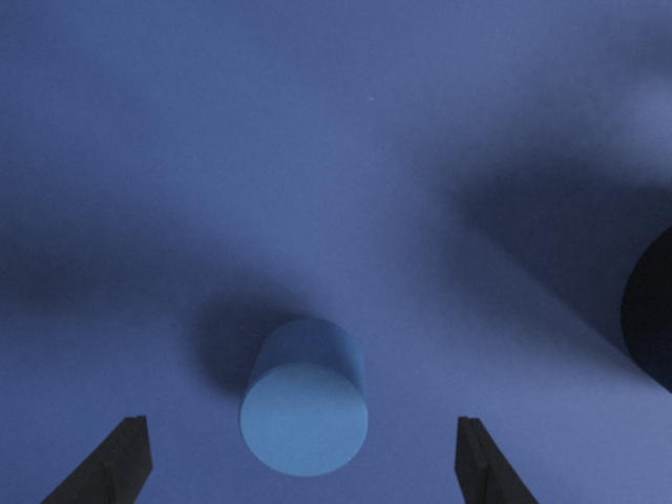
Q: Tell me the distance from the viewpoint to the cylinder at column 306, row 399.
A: 5.3 inches.
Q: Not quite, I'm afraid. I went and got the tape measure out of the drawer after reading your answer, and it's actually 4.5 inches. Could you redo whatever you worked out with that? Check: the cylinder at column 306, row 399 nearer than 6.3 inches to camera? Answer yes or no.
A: Yes.
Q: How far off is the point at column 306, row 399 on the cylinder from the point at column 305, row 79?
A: 3.3 inches.
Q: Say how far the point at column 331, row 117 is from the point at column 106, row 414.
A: 4.7 inches.
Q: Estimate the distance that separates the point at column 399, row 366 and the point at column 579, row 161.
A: 3.1 inches.
